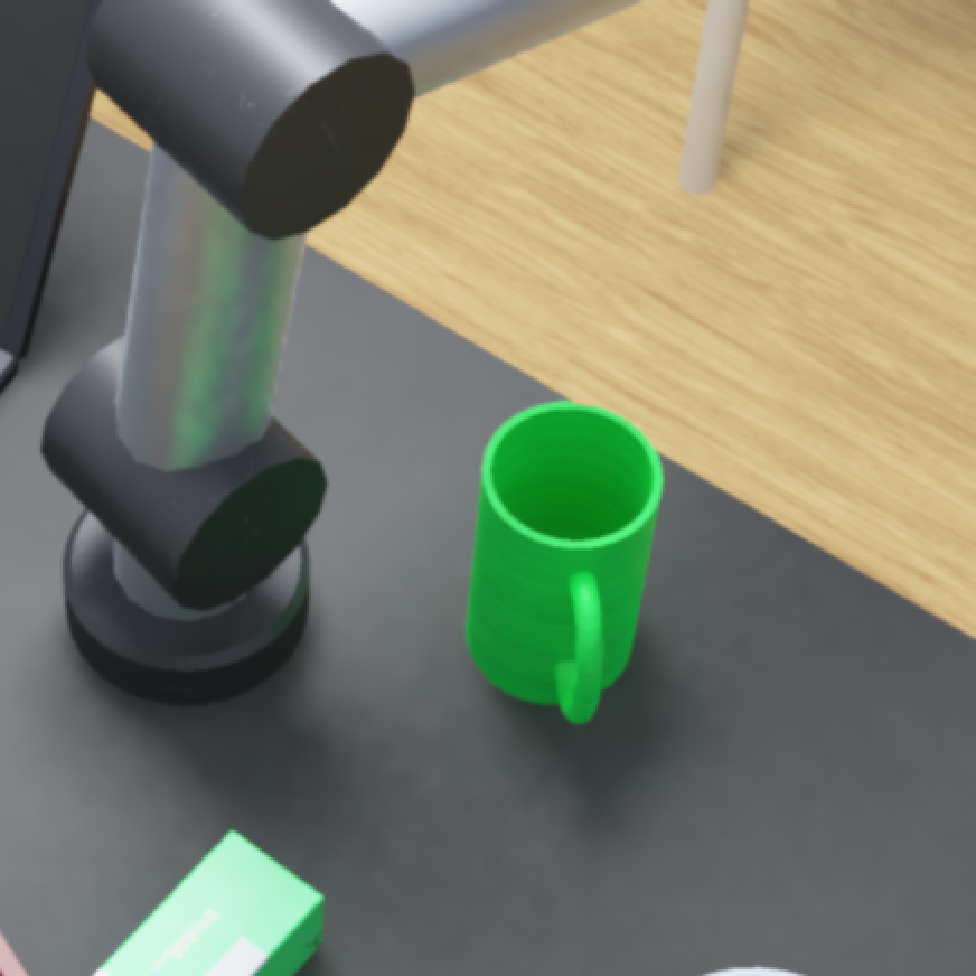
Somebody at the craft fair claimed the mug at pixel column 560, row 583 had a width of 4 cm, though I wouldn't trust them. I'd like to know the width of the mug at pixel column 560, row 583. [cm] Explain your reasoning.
Distance: about 122.1 cm
Opposite edges: (475, 543), (644, 574)
Span in pixels = sqrt((644 - 475)^2 + (574 - 543)^2) = 172 px
Focal length: about 3150 px
Actual span = distance * span in pixels / focal length = 122.1 * 172 / 3150 = 6.7 cm
